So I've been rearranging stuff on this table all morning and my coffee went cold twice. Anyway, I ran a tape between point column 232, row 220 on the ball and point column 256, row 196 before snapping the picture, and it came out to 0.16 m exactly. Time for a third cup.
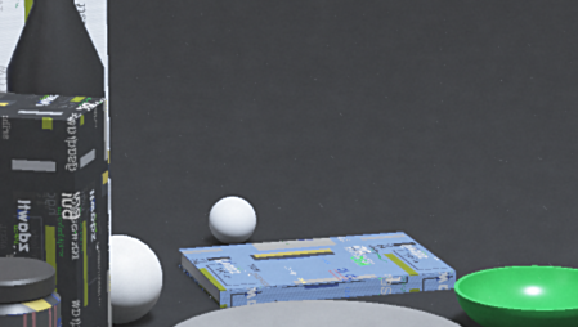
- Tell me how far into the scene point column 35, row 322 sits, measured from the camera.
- 1.48 m
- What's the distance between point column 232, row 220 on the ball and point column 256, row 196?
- 0.16 m
